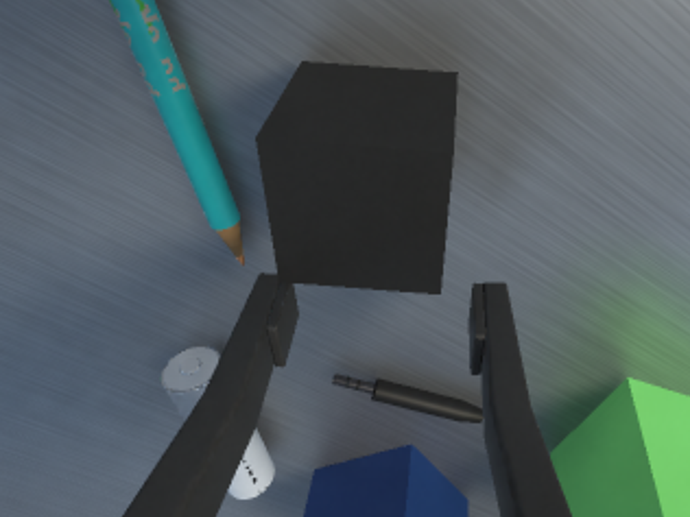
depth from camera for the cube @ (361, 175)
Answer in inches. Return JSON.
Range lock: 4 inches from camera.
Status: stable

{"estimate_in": 4}

